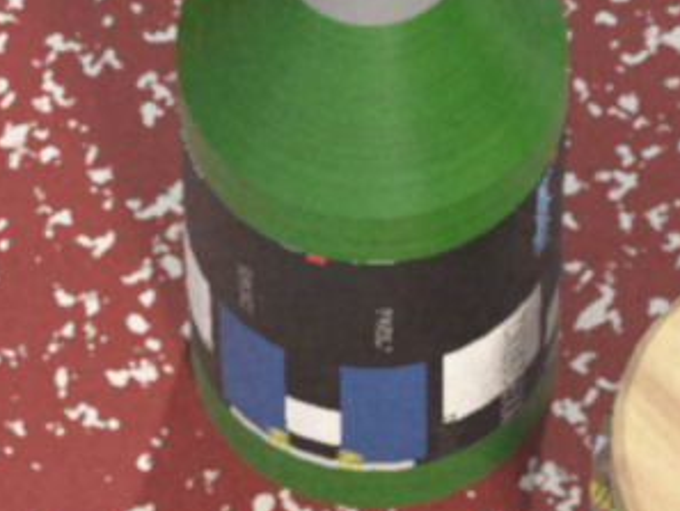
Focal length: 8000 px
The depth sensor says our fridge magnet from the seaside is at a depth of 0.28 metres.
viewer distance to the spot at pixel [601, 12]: 1.43 metres
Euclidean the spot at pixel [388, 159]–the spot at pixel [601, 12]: 0.15 metres
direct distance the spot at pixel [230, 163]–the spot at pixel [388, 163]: 0.03 metres
